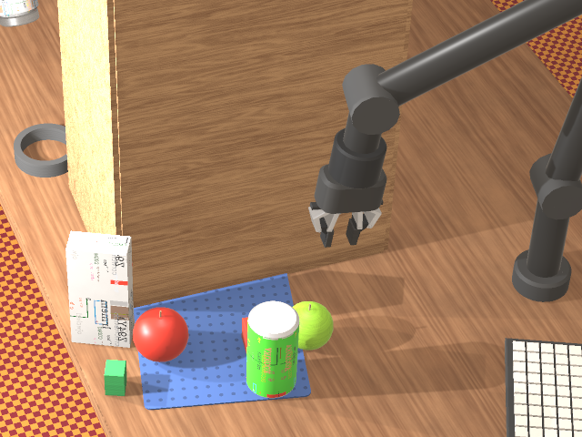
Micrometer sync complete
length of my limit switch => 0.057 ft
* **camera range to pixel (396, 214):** 9 ft.
